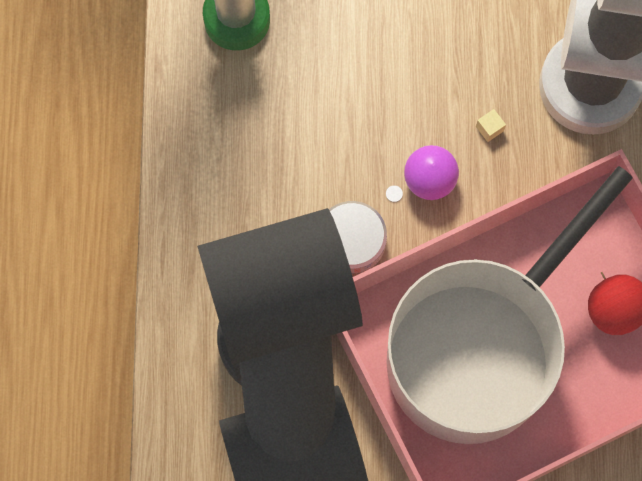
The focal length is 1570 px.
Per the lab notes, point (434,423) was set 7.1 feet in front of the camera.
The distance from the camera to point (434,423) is 7.1 feet.
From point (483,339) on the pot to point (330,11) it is 1.9 feet.
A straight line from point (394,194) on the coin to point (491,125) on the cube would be 0.6 feet long.
